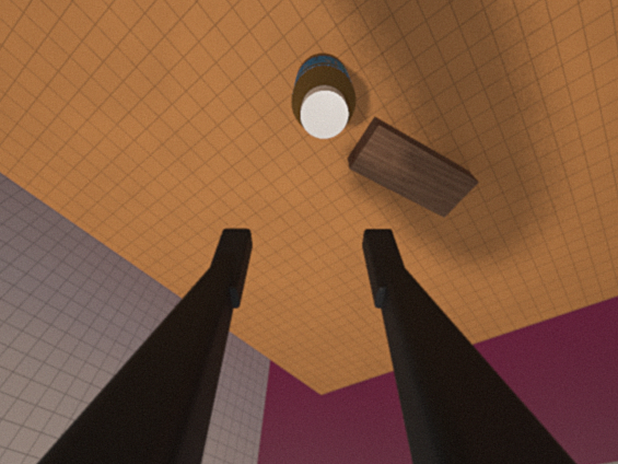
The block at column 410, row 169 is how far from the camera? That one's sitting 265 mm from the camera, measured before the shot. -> 265 mm
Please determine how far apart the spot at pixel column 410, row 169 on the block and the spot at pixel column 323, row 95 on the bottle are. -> 125 mm
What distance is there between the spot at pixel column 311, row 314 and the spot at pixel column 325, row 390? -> 206 mm
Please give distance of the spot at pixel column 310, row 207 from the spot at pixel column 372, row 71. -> 136 mm
